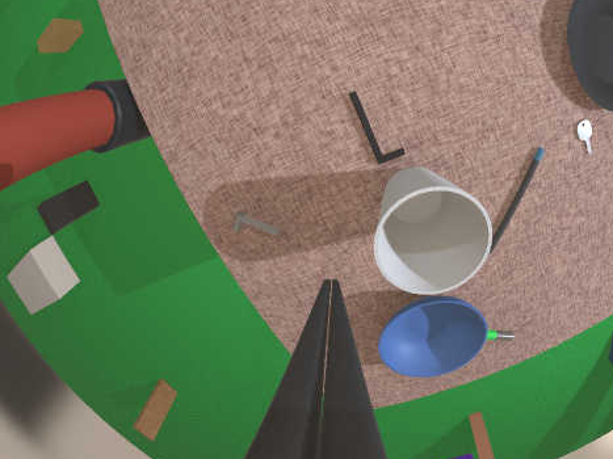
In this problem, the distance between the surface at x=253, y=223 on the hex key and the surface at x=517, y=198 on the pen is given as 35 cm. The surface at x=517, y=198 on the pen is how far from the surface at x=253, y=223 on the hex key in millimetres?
I get 350 millimetres.
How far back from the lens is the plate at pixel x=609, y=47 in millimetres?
That's 226 millimetres.
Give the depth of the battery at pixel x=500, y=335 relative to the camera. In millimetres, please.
The depth is 435 millimetres.
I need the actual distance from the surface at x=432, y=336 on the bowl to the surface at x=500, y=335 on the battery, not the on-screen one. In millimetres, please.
It comes to 119 millimetres.
